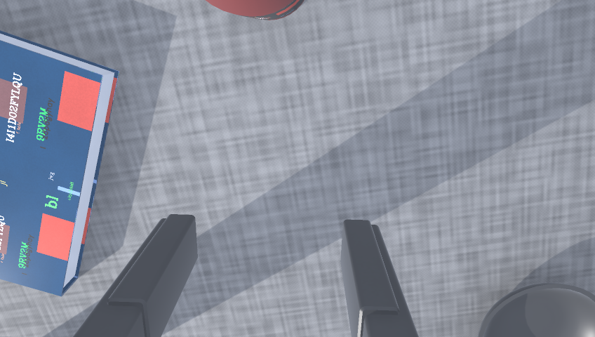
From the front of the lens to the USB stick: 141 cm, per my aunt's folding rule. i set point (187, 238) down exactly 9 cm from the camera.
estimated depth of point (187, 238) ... 9 cm
